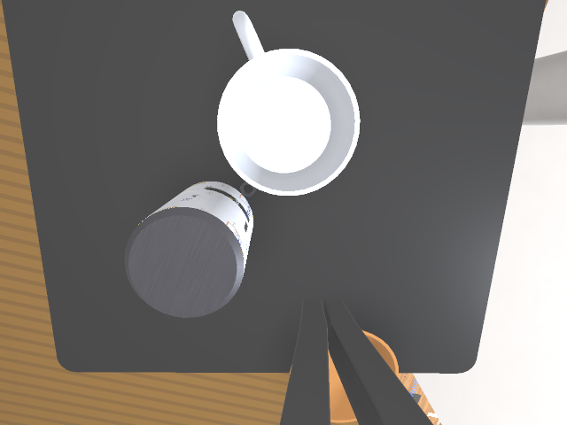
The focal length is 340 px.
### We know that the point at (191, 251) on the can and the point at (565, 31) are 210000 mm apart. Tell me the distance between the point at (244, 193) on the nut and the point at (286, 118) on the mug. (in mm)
around 75 mm

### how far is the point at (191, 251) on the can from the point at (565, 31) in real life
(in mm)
210000 mm can't be right. It looks like about 853 mm.

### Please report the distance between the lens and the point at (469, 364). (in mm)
around 362 mm

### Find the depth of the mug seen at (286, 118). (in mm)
around 290 mm

